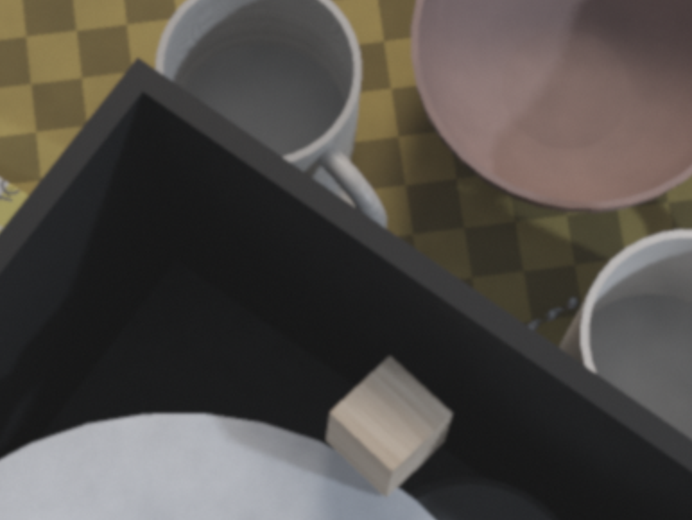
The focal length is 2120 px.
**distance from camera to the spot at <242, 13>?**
About 35.9 inches.

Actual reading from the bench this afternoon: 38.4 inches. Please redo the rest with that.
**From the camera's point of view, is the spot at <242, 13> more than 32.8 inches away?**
Yes.

